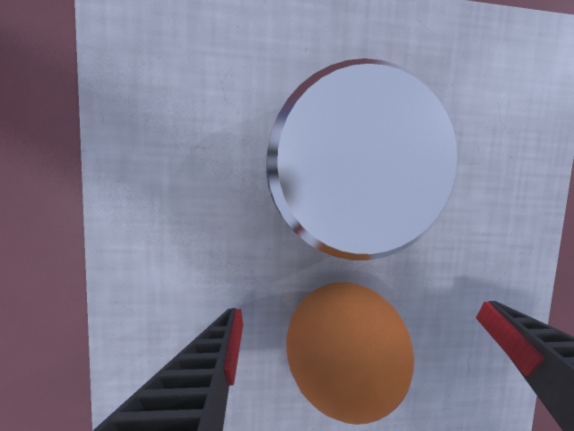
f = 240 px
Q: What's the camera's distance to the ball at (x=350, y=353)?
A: Approximately 8.8cm.
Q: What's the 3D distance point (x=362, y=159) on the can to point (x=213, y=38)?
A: Around 9.7cm, point to point.
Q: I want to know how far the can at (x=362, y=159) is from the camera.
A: I'd estimate 9.8cm.
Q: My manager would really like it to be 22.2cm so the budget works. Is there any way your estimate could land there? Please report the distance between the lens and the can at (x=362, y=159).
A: Roughly 9.8cm from the viewpoint.
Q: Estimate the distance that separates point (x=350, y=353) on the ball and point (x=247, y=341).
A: roughly 7.2cm
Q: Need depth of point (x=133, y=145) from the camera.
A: Around 12.2cm.
